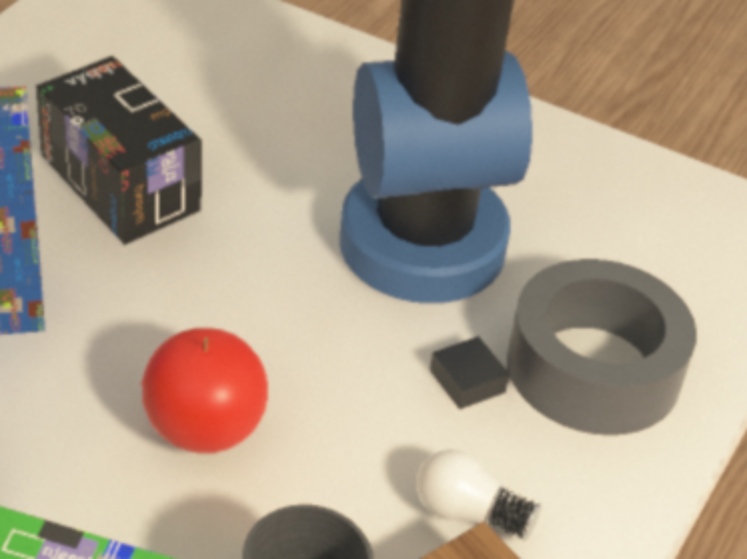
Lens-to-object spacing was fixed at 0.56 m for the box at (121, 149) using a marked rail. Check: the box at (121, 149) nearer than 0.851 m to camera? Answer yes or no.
Yes.

